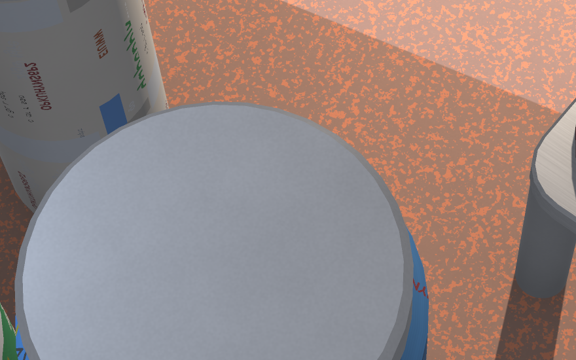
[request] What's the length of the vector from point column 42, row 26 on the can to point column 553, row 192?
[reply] The vector from point column 42, row 26 on the can to point column 553, row 192 has a length of 0.139 m.
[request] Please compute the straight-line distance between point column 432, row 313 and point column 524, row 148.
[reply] A straight line from point column 432, row 313 to point column 524, row 148 would be 0.064 m long.
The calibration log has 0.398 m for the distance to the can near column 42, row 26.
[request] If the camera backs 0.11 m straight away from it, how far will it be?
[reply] It works out to 0.508 m.
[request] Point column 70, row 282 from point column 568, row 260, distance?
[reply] Straight-line distance, point column 70, row 282 to point column 568, row 260: 0.188 m.
